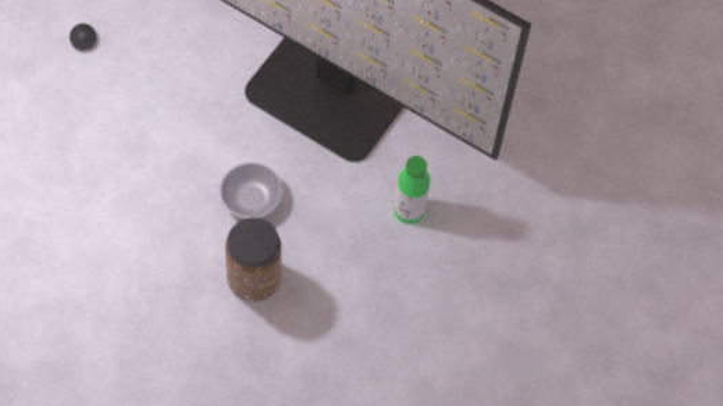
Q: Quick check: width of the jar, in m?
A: 0.08 m
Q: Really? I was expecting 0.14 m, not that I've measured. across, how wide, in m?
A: 0.08 m
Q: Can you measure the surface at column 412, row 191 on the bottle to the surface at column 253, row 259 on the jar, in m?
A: 0.25 m
